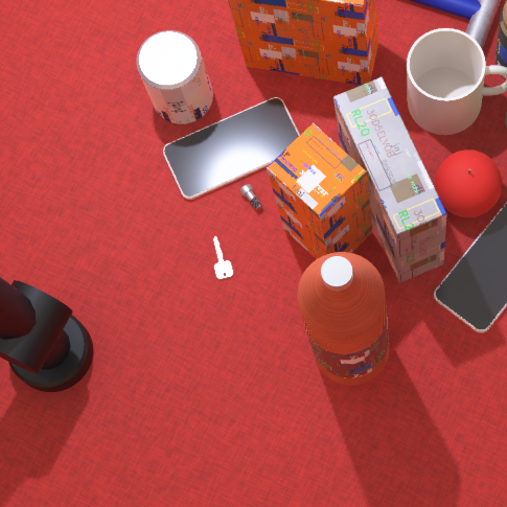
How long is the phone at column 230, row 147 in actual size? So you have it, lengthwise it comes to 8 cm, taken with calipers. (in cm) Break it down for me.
True size ≈ 8.0 cm (given)
Answer: 8.0 cm
